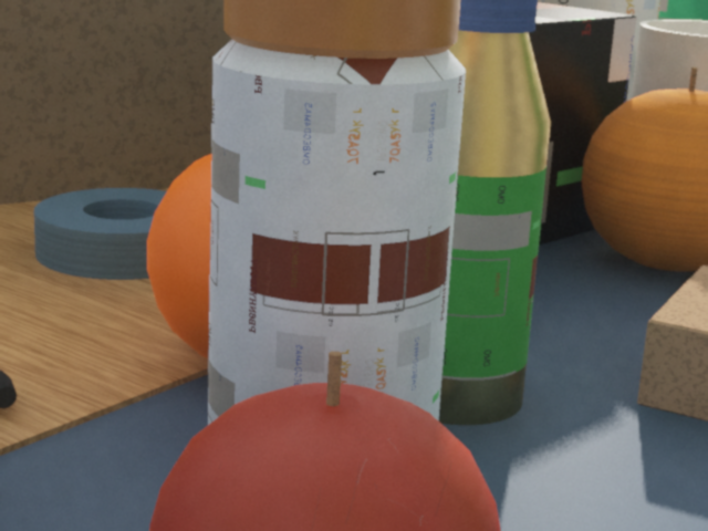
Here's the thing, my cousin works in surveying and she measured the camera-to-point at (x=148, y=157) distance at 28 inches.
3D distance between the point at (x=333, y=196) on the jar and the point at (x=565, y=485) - 5.5 inches
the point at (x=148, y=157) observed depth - 28 inches
